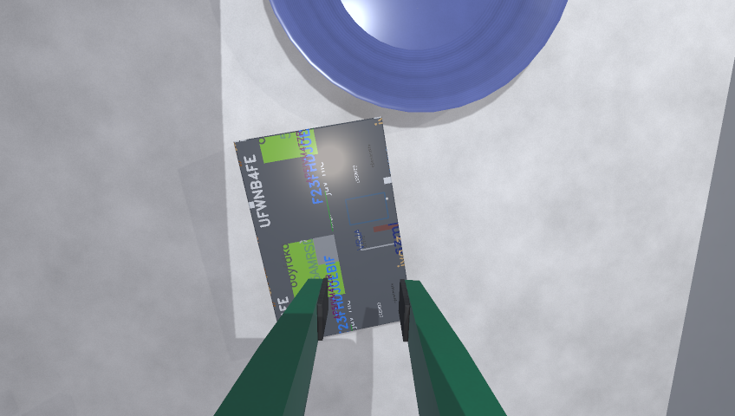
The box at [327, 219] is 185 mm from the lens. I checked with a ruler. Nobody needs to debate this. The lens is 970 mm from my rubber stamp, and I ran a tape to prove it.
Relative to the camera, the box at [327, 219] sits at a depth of 185 mm.
